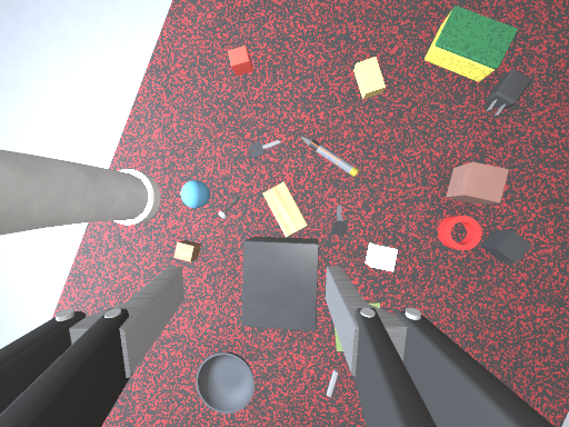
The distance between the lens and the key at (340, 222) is 382 millimetres.
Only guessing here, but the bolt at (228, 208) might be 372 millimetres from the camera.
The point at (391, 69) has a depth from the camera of 379 millimetres.
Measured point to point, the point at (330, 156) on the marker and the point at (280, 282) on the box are 197 millimetres apart.
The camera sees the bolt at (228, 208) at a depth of 393 millimetres.
